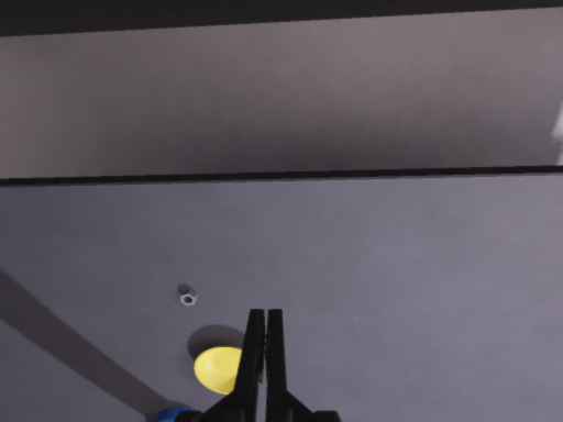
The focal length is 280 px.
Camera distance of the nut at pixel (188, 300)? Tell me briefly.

Close to 33.7 centimetres.

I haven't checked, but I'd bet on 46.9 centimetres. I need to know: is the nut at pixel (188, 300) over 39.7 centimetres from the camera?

no

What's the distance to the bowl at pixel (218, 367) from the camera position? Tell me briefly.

Depth: 38 centimetres.

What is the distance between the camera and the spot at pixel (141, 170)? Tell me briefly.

That's 101.9 centimetres.

